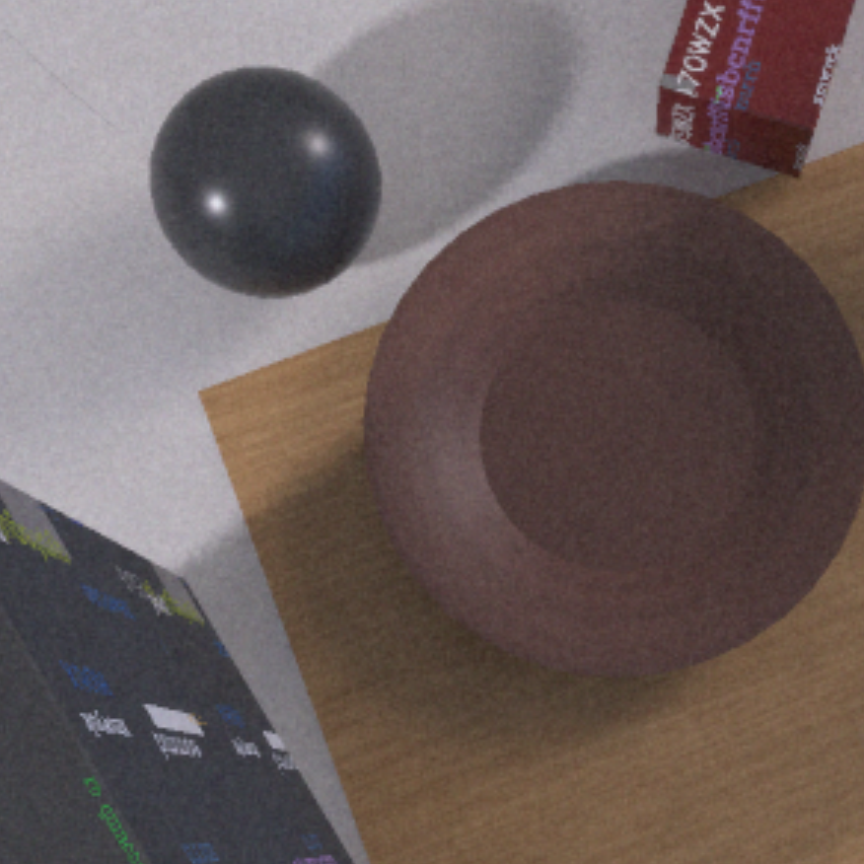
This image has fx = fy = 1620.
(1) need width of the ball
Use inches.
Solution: My estimate is 2.5 in.
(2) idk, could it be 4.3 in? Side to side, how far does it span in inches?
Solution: I'd put it at 2.5 in.
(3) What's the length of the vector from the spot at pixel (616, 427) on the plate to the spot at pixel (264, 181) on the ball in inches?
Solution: Roughly 5 in in a straight line.
